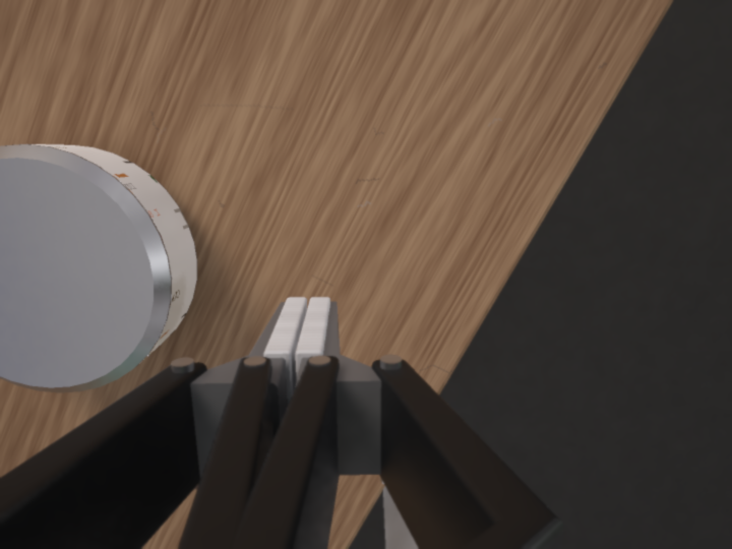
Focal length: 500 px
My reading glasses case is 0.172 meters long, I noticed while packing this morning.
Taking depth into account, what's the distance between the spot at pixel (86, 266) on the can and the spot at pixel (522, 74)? That's roughly 0.163 meters.
